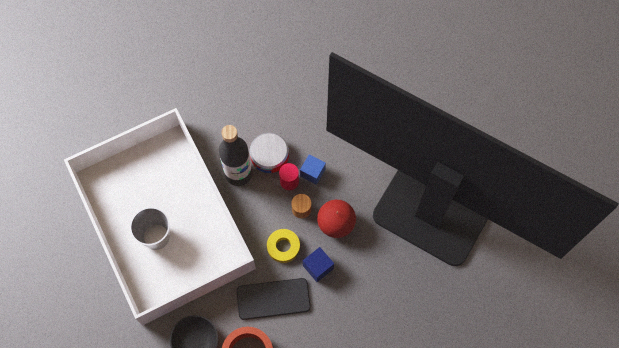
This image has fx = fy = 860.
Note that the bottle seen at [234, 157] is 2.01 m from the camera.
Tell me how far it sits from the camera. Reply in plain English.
The depth is 2.01 m.

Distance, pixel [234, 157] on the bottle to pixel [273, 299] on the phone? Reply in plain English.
It comes to 0.36 m.

